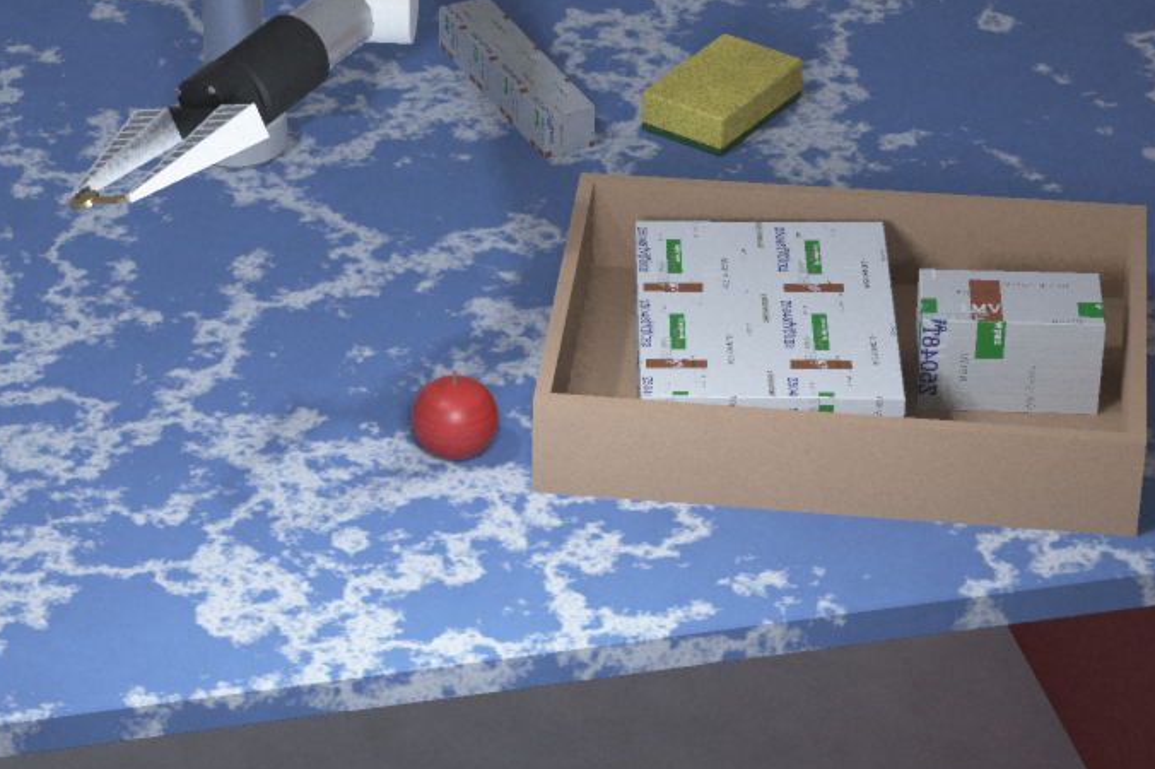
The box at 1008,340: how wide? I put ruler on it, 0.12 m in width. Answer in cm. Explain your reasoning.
Physical size = 12.0 cm (from the question)
No estimate is needed, so the answer is 12.0 cm.
